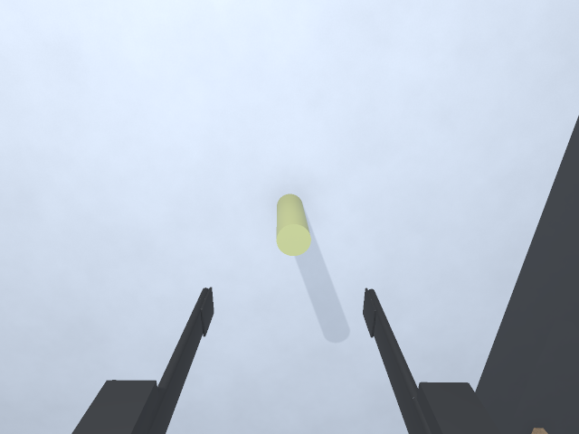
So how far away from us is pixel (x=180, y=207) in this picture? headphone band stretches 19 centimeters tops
Approximately 26.9 centimeters.
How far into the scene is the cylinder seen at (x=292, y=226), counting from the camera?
Approximately 20.1 centimeters.
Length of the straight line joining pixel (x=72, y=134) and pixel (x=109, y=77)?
Approximately 5.4 centimeters.
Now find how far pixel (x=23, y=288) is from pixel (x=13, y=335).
Approximately 5.6 centimeters.
